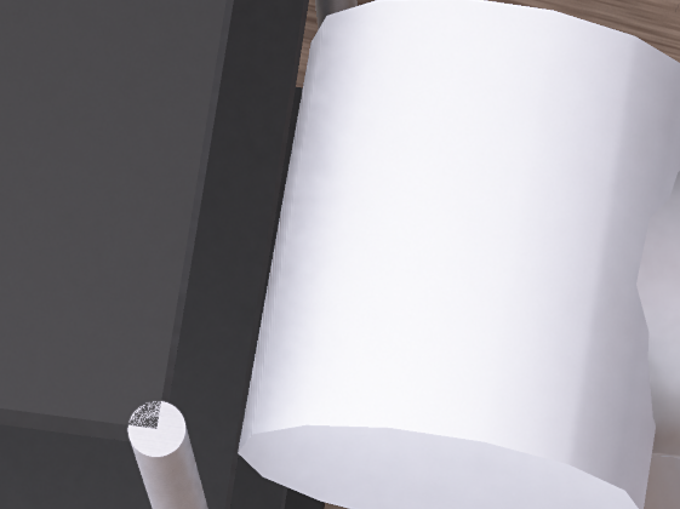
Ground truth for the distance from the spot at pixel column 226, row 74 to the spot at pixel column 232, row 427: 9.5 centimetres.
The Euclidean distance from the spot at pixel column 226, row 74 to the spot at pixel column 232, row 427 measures 9.5 centimetres.
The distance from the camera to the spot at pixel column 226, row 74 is 105.6 centimetres.
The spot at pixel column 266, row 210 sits 104.5 centimetres from the camera.
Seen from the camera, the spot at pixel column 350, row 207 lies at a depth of 87.8 centimetres.
